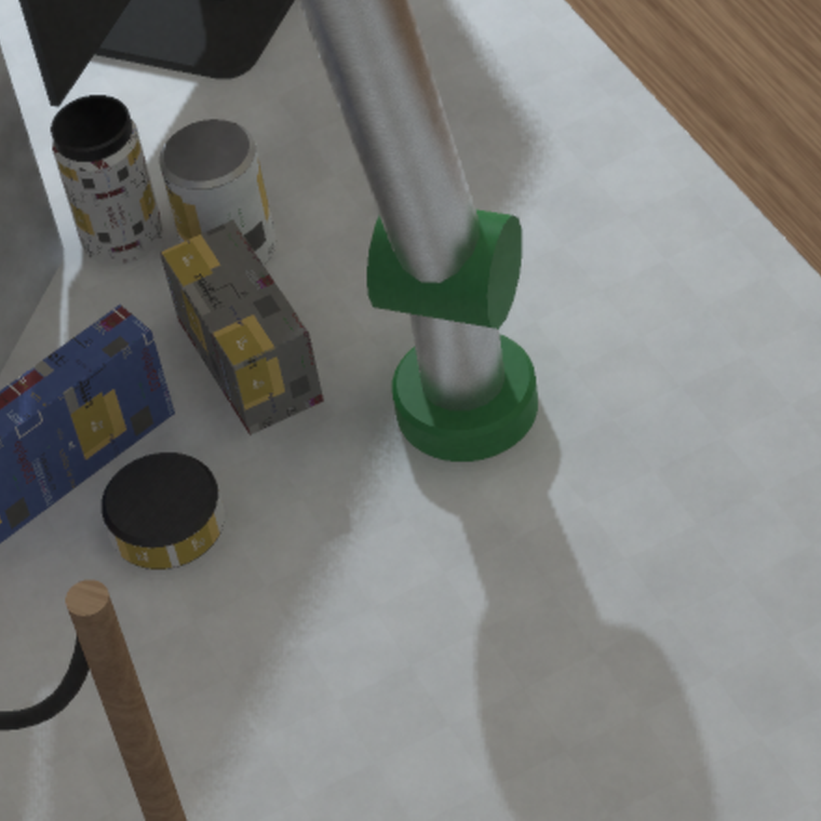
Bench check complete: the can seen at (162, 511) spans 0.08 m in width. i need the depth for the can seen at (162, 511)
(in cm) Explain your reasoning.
Actual size ≈ 8.0 cm (from the question)
Edges: (107, 529), (218, 492)
Size in pixels = sqrt((218 - 107)^2 + (529 - 492)^2) = 117 px
Focal length ≈ 2560 px
Distance = focal length * actual size / size in pixels = 2560 * 8.0 / 117 = 175.0 cm
